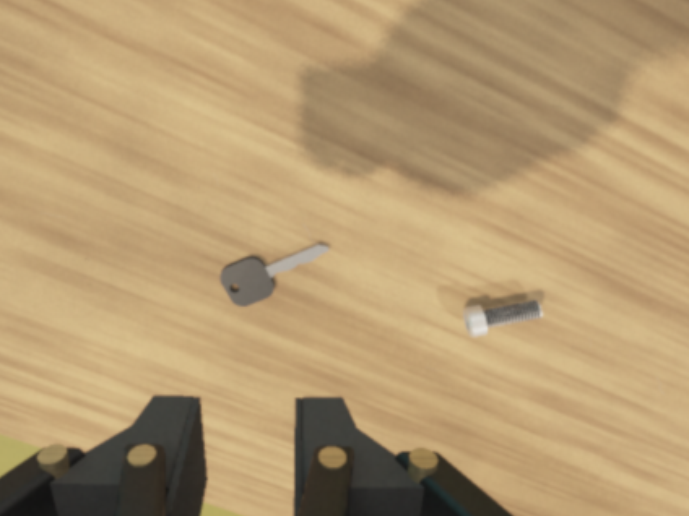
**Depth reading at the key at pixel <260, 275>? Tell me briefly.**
0.22 m or so.

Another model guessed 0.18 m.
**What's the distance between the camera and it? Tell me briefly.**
Approximately 0.22 m.

